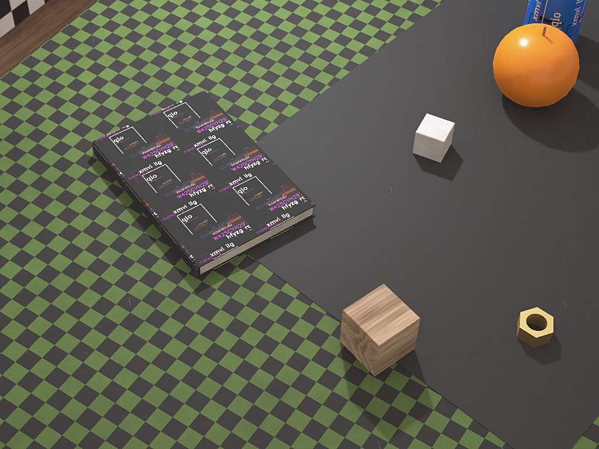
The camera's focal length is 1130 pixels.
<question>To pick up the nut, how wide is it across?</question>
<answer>about 28 mm</answer>
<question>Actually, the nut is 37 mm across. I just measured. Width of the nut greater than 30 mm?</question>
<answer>yes</answer>
